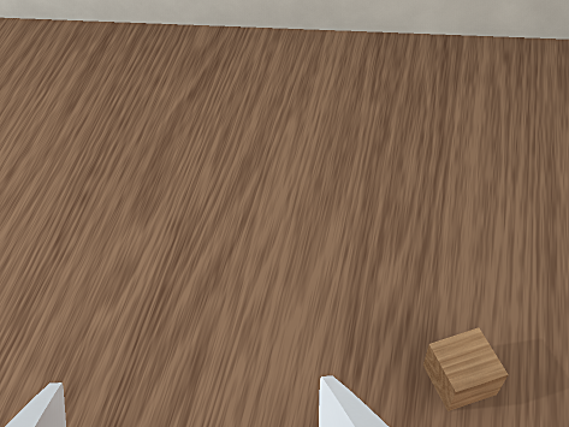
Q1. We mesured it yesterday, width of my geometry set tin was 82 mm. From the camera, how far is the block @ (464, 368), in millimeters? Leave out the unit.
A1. 451

